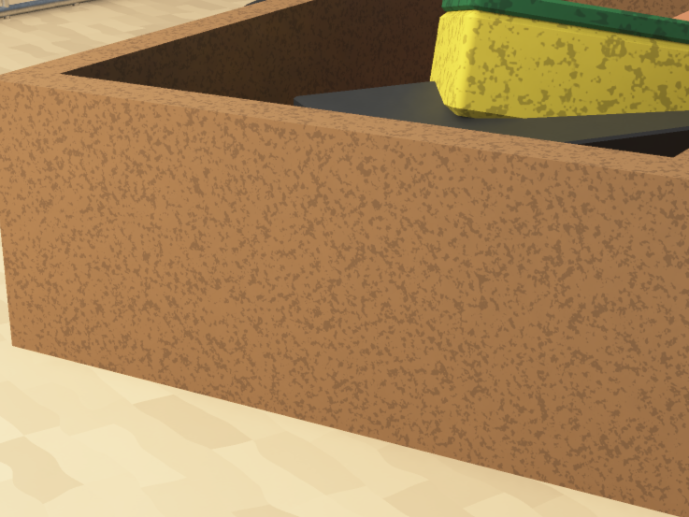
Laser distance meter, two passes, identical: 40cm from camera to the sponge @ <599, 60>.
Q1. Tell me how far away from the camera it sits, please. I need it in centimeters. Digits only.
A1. 40

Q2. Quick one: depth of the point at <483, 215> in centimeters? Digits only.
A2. 32.9

